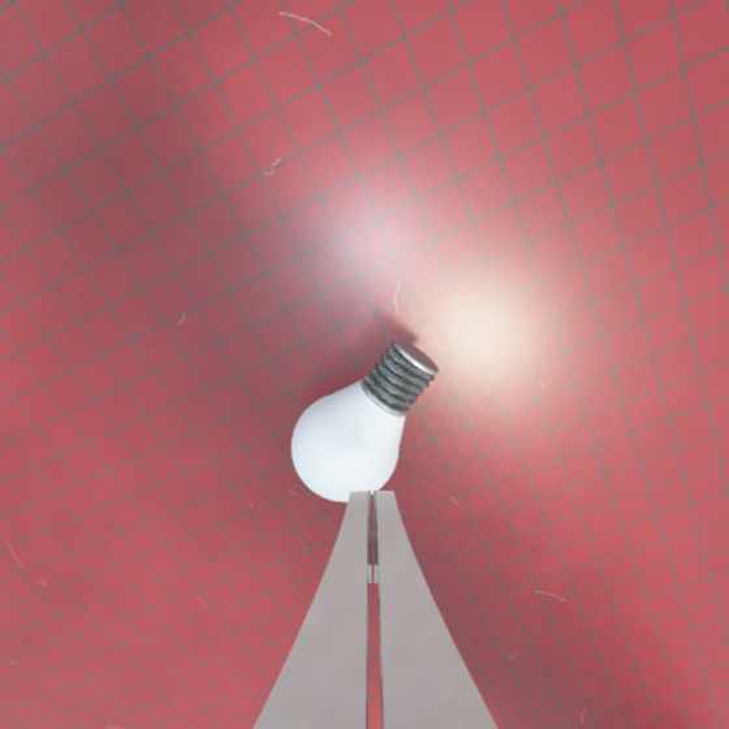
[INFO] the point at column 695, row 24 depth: 17.2 cm.
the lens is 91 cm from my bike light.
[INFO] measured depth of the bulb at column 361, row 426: 18.7 cm.
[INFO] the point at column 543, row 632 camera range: 28.3 cm.
